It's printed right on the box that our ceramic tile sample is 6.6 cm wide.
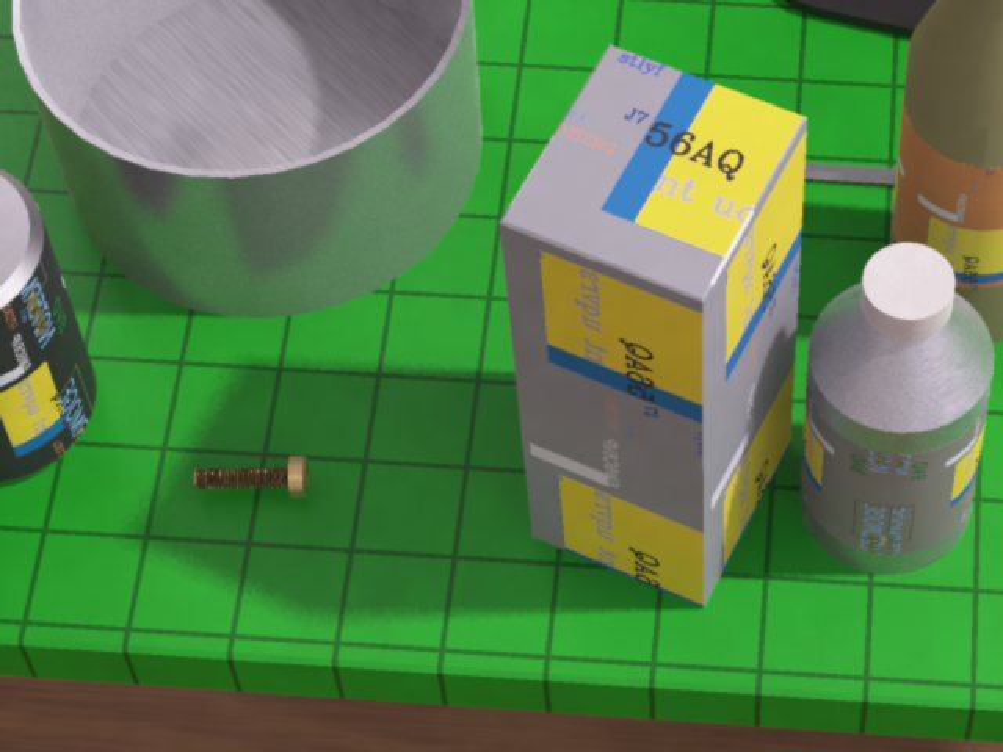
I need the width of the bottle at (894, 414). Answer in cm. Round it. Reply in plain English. Roughly 6 cm.
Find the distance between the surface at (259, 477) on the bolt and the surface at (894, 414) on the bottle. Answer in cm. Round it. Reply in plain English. The distance is about 25 cm.
